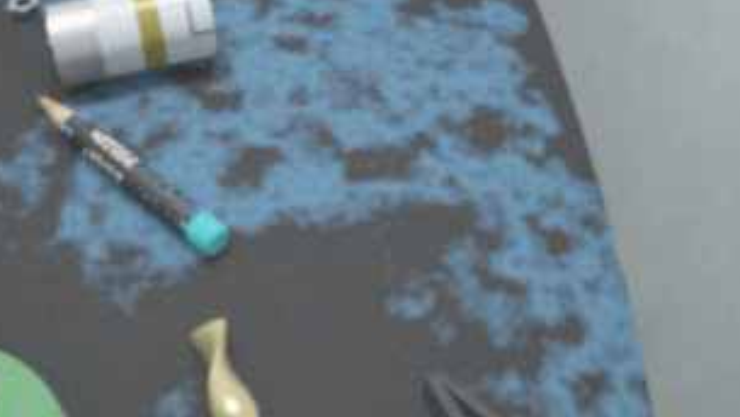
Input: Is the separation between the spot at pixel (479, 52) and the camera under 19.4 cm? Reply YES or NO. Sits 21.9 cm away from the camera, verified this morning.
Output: NO
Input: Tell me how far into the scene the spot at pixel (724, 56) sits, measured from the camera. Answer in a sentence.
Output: The scene depth at the spot at pixel (724, 56) is 35.2 cm.
